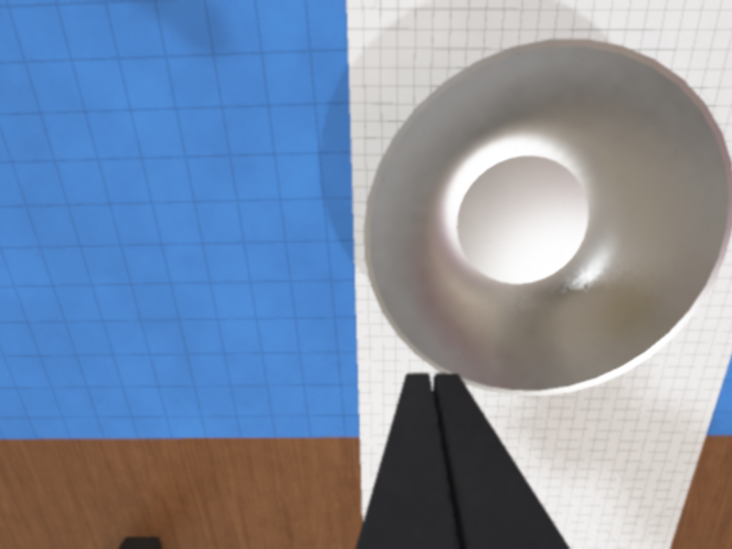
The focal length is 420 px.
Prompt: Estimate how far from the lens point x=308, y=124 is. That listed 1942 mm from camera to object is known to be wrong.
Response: approx. 247 mm

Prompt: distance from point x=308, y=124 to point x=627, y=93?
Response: approx. 166 mm

